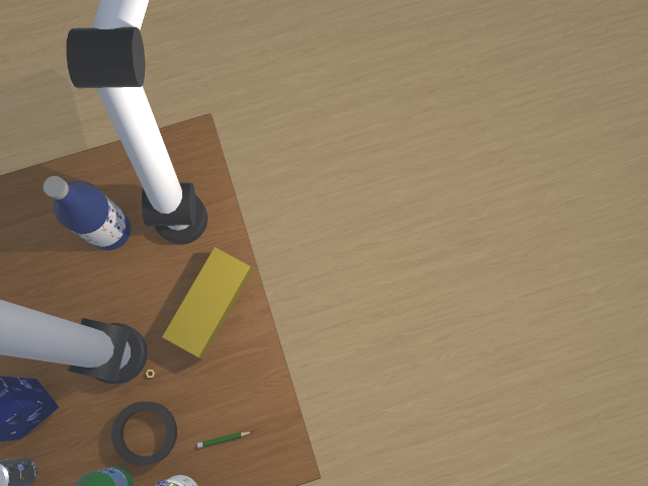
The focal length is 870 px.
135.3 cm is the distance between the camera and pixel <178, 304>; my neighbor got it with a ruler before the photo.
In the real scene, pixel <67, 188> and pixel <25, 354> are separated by 27 cm, point to point.
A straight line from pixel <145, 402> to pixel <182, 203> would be 30.9 cm long.
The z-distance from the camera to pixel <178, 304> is 135.3 cm.
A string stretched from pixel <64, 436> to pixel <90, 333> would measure 29 cm.
